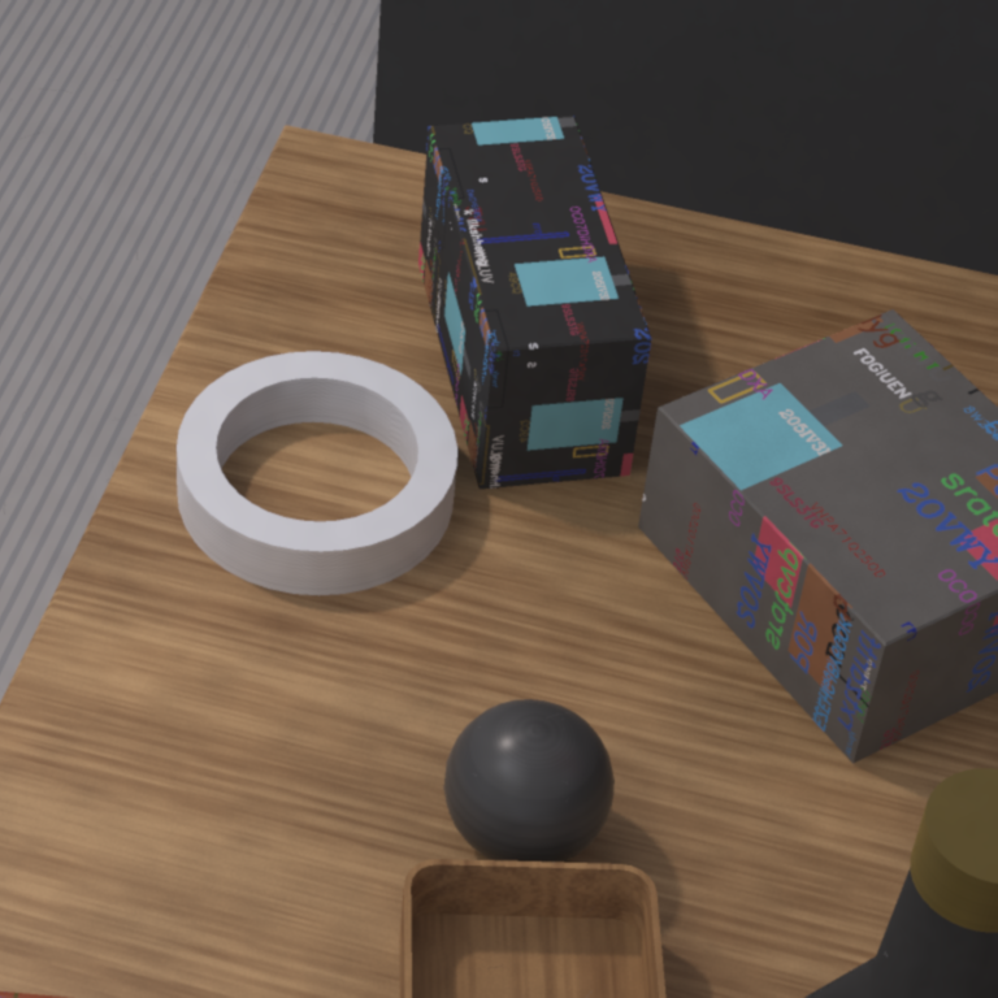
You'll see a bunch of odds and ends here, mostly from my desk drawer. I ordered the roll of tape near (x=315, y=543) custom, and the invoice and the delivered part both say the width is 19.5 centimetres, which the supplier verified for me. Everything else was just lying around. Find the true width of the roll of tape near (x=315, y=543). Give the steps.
Actual span ~ 19.5 cm (as stated)
No estimate is needed, so the answer is 19.5 cm.
